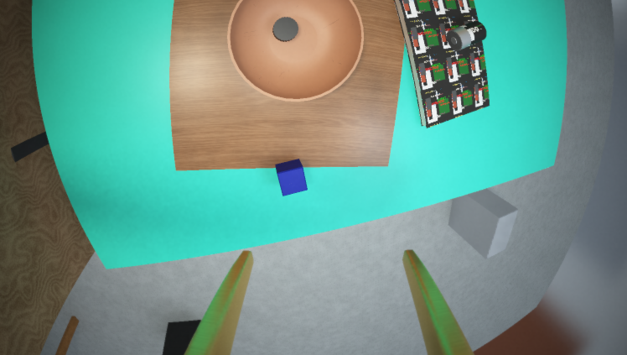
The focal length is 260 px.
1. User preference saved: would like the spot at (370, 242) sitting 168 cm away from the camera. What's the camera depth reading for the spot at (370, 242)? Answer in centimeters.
About 149 cm
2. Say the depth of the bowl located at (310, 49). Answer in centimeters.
About 30 cm
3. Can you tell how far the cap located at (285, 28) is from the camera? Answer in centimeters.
About 27 cm
